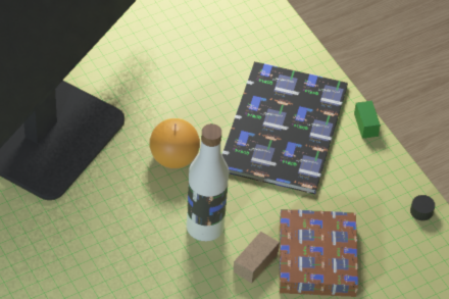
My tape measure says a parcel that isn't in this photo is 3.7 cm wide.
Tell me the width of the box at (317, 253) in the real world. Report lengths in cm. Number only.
12
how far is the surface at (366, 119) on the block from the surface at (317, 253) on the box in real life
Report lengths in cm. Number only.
28
